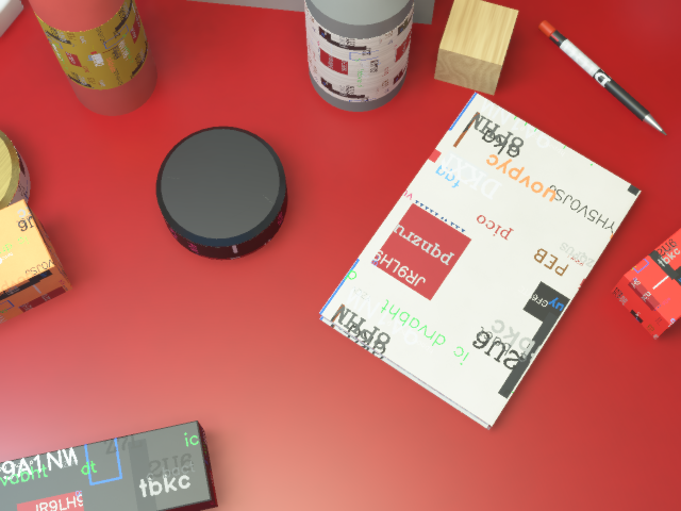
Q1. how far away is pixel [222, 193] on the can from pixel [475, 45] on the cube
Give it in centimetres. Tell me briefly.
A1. About 19.6 cm apart.

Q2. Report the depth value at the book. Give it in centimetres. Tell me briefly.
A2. Roughly 72.8 cm from the viewpoint.

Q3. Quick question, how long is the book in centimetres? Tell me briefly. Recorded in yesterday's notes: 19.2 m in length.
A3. Roughly 19.2 cm. The 19.2 m figure must have the wrong number or unit.

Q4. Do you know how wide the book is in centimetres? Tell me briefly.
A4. Around 12.9 cm, I'd say.

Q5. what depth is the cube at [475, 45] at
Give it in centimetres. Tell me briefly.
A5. That's 74.6 cm.

